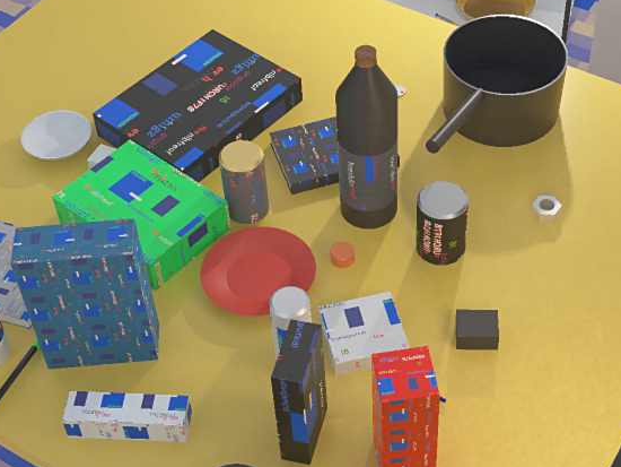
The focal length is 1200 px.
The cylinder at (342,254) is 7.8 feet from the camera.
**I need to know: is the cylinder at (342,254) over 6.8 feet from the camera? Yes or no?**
Yes.

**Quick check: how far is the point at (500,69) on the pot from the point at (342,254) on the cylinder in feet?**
2.2 feet.

